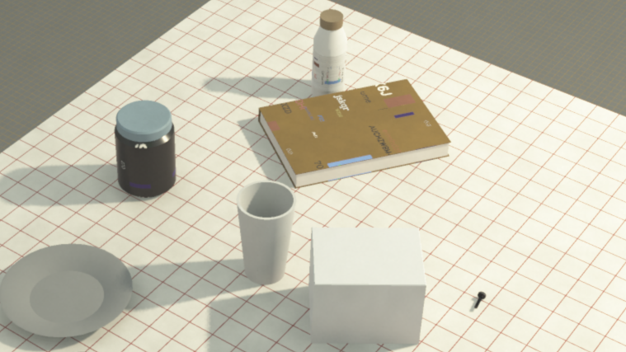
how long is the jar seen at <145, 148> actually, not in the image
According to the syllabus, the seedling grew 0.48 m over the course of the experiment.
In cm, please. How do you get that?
Distance ~ 167.4 cm
Edge pixels: (143, 100), (147, 197)
Size in pixels = sqrt((147 - 143)**2 + (197 - 100)**2) = 97 px
Focal length ~ 1400 px
Real size = distance * size in pixels / focal length = 167.4 * 97 / 1400 = 11.6 cm
